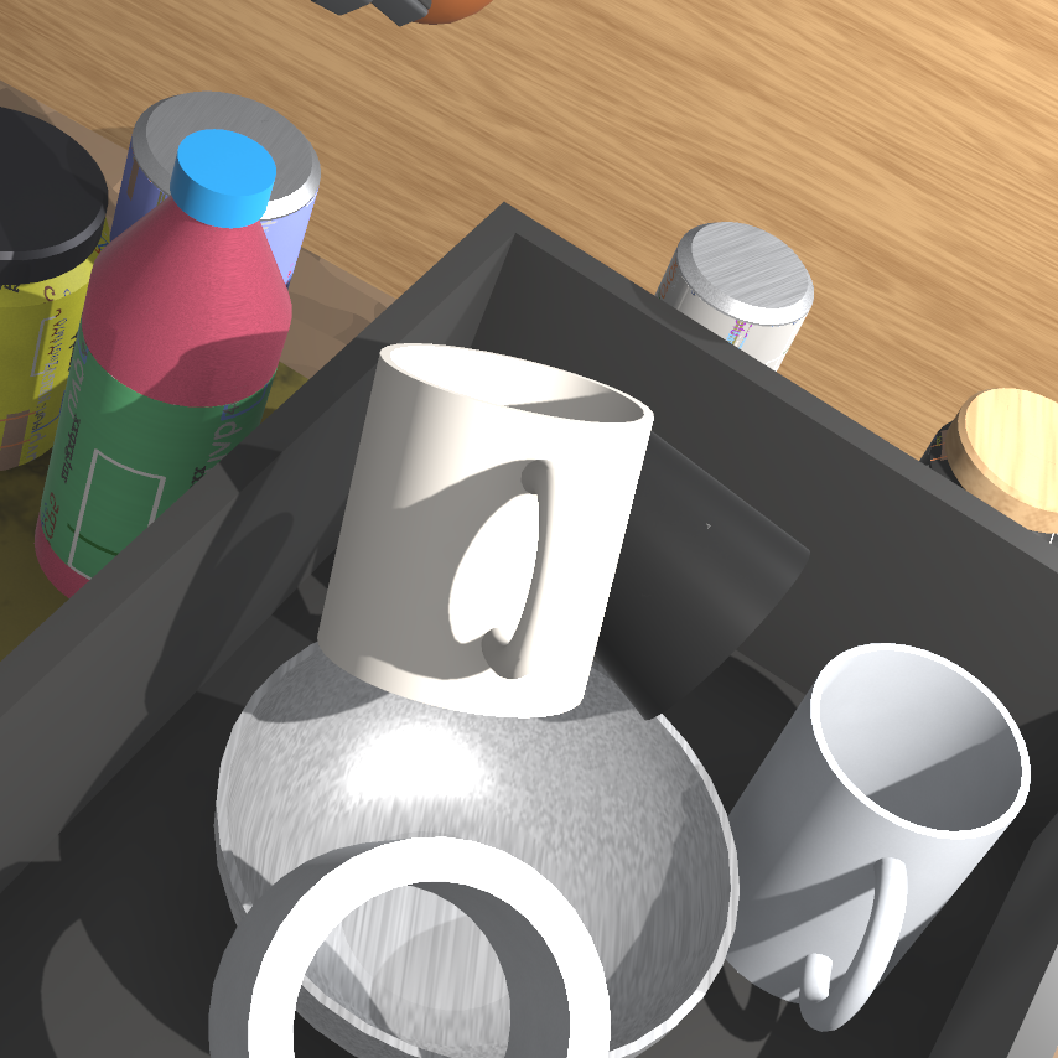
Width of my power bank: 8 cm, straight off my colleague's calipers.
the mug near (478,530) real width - 8 cm.
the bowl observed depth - 76 cm.
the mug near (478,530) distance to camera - 62 cm.
